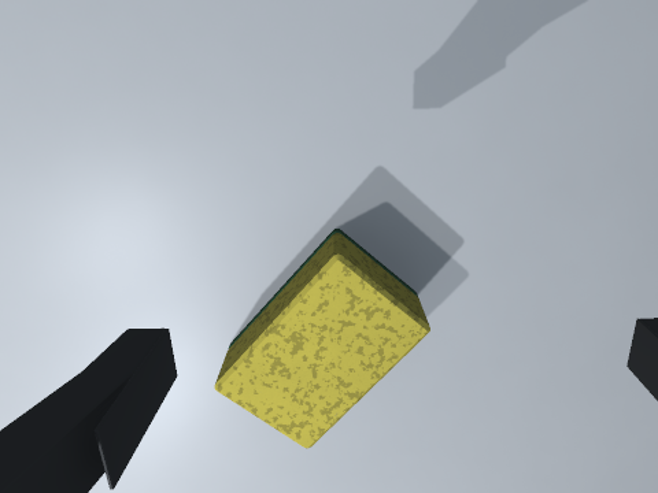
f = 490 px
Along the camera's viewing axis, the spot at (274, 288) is 25.2 centimeters out.
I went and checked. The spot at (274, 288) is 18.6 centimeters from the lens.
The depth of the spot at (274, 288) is 18.6 centimeters.
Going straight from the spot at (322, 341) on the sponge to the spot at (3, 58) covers 13.4 centimeters.
